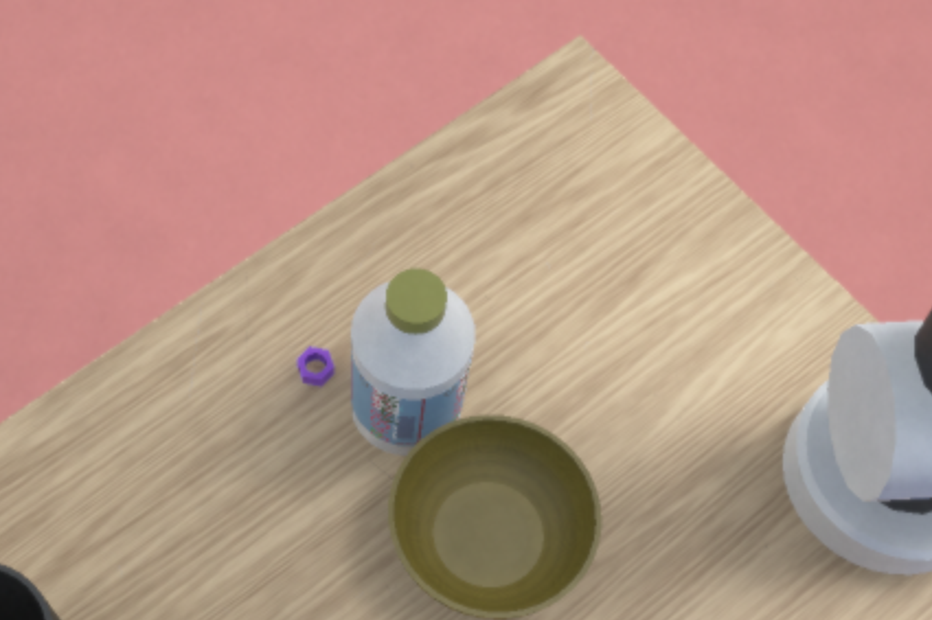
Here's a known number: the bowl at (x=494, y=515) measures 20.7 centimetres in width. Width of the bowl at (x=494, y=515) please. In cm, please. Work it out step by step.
Actual size ≈ 20.7 cm (your figure)
So the width is 20.7 cm.
